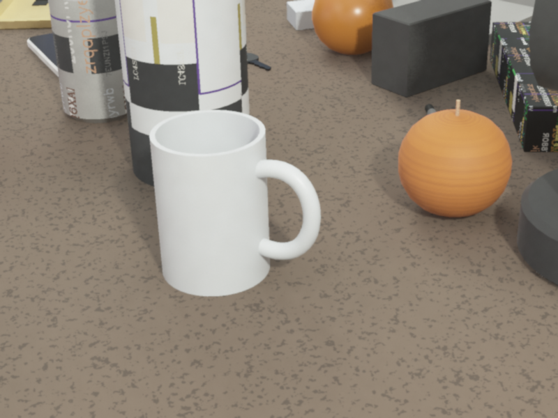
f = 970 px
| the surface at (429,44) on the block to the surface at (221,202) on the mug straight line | 353 mm |
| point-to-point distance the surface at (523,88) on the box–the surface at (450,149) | 171 mm |
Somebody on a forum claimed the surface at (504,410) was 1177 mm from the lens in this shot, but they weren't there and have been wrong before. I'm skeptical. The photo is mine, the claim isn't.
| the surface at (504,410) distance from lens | 468 mm |
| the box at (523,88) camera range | 740 mm |
